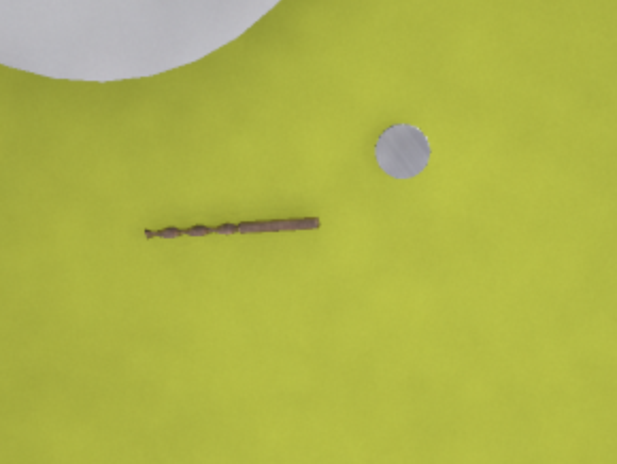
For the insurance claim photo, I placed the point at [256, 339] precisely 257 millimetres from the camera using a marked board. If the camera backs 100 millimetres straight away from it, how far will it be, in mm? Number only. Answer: 357
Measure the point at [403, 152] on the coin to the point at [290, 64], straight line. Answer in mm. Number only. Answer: 45
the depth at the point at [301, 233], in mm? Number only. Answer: 241
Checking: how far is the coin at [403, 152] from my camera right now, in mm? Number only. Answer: 224
